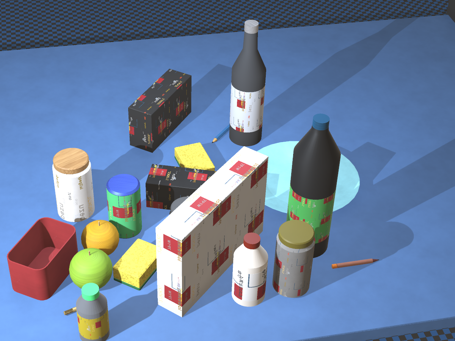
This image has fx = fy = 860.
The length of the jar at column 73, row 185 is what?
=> 0.15 meters.
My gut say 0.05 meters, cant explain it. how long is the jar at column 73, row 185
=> 0.15 meters.
